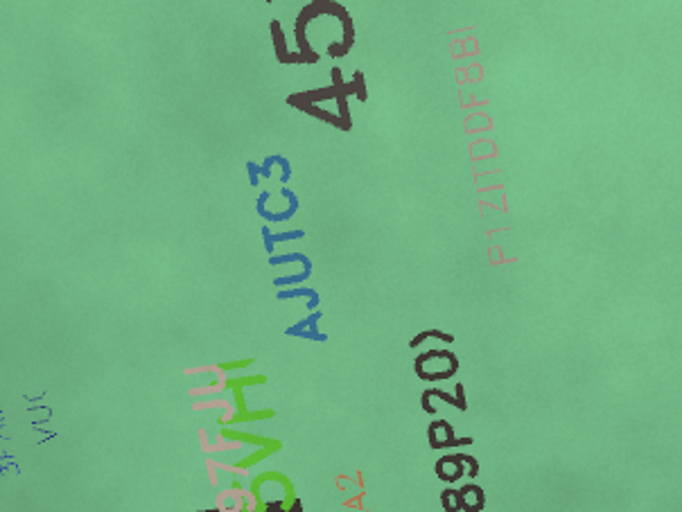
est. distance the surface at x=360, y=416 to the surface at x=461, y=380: 27 mm
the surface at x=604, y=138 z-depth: 187 mm
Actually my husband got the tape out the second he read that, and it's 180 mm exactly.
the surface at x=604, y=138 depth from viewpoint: 180 mm
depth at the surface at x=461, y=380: 197 mm
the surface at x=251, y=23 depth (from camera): 187 mm
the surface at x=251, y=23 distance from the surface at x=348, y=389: 89 mm
